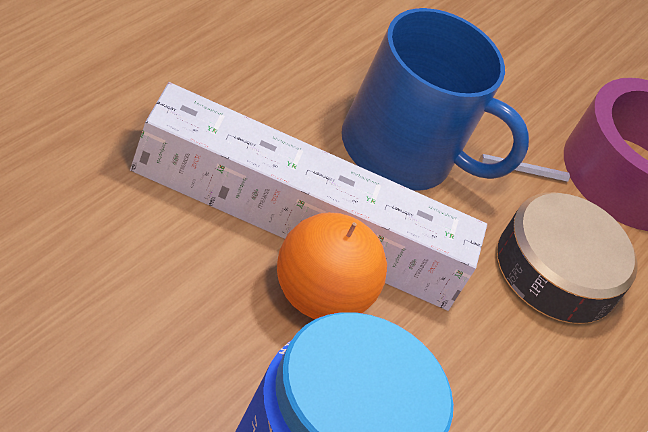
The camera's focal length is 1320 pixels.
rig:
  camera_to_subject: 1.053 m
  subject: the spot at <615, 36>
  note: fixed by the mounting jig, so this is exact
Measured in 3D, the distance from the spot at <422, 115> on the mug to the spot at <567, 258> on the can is 0.126 m.
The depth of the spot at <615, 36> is 1.053 m.
